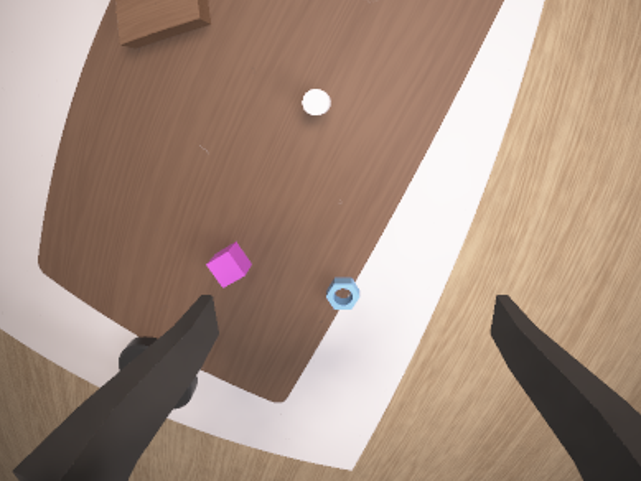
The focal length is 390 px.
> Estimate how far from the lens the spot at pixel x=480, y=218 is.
95.3 centimeters or so.
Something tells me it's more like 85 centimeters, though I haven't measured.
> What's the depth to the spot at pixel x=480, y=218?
The spot at pixel x=480, y=218 sits about 95.3 centimeters away.
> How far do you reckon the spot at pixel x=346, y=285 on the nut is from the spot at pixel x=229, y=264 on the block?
Somewhere around 10 centimeters.
